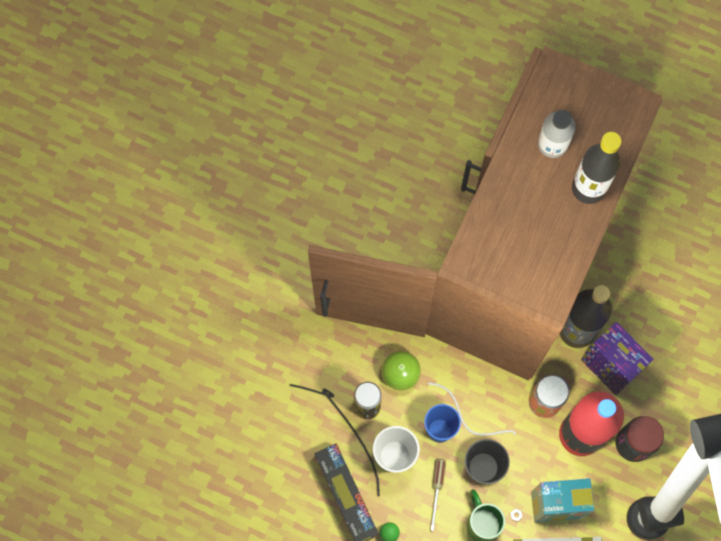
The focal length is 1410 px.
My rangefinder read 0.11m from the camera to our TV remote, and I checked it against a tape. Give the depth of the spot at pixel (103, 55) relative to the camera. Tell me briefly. I'd say 3.01m.
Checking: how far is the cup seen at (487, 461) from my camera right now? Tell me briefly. Looks like 2.78m.
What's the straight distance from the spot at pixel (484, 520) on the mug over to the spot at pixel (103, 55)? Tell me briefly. That's roughly 1.26m.
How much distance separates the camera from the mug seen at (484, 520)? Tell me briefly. I'd say 2.75m.
